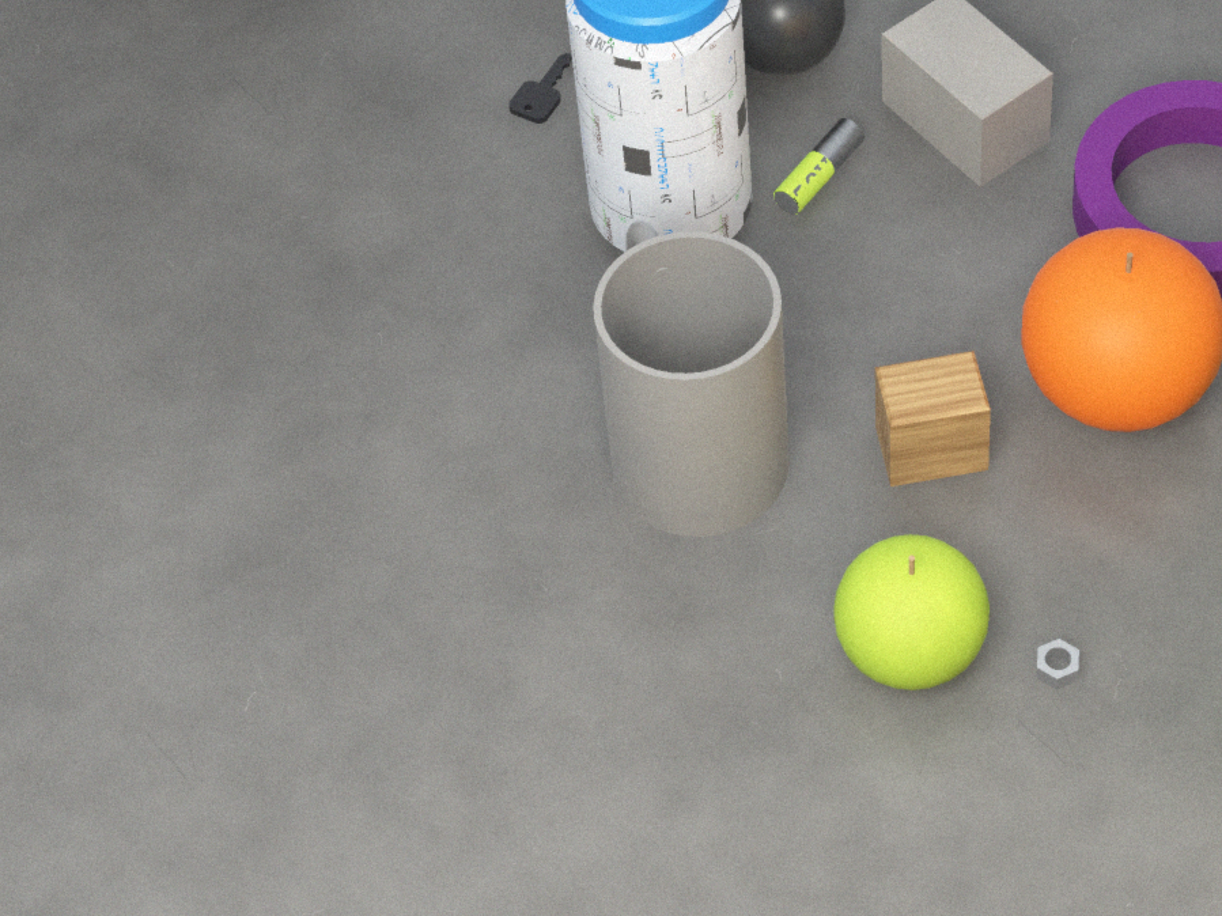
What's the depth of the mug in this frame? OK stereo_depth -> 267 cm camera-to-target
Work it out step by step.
Depth ≈ 267.0 cm (as stated)
There's nothing to calculate: the depth is 267.0 cm.
